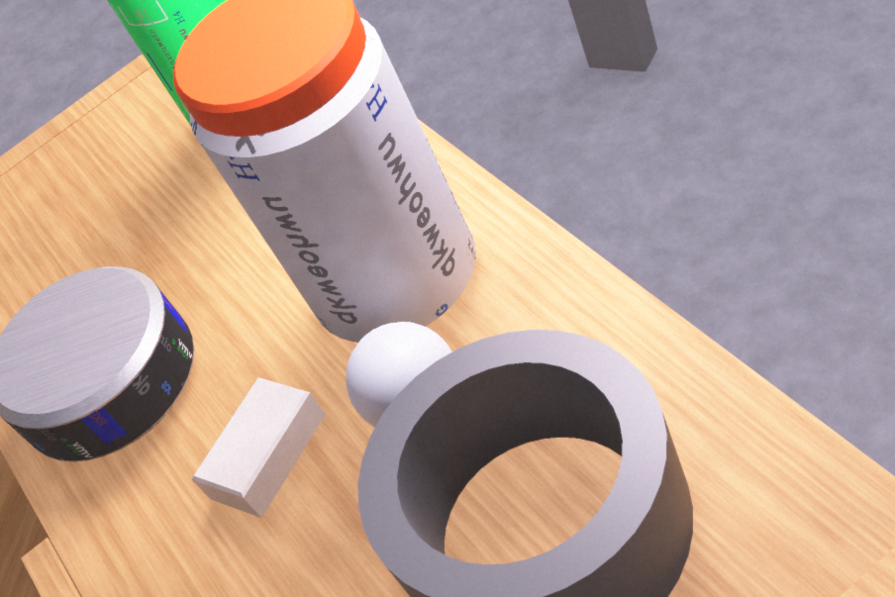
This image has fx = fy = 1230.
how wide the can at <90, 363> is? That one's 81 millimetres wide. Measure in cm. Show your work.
Real size = 8.1 cm (given)
So the width is 8.1 cm.
